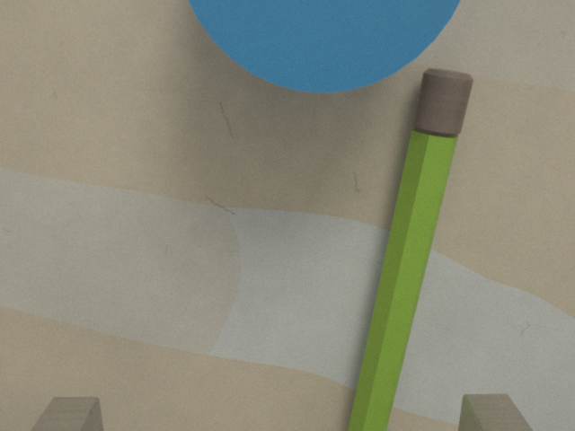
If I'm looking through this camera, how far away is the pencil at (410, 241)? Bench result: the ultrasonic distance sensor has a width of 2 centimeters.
12 centimeters
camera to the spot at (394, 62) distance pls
8 centimeters
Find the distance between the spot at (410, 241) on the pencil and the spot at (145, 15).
7 centimeters
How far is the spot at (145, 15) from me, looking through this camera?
11 centimeters
